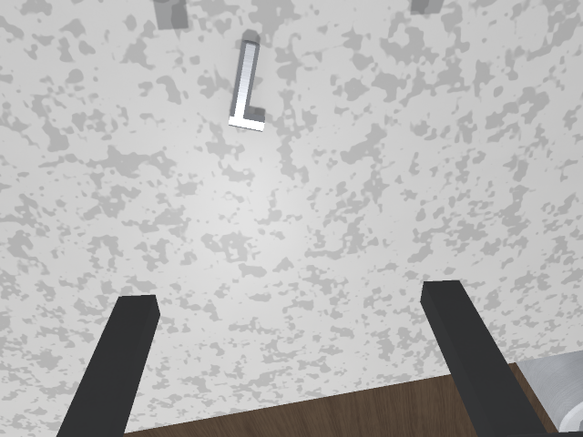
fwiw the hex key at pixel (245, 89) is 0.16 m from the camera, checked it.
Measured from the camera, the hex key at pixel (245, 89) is 0.16 m away.
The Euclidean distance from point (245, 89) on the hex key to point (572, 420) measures 0.3 m.
